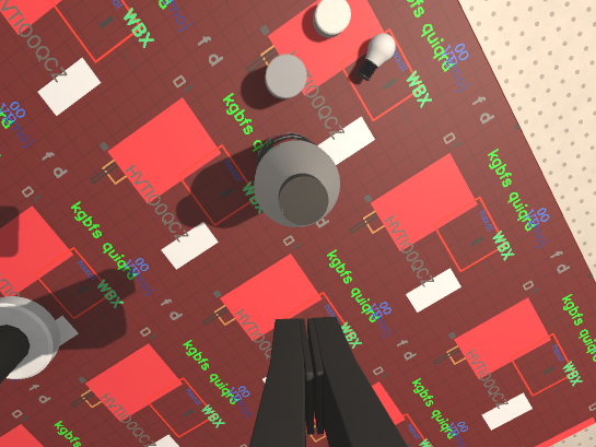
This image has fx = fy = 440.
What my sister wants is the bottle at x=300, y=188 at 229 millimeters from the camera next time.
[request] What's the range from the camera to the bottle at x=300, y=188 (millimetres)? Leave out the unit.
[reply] 264
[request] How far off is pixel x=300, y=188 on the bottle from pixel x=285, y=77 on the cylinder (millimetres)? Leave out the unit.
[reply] 149
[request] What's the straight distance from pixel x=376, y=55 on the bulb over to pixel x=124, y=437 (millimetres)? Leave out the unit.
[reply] 497
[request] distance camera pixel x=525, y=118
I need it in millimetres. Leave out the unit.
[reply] 1370
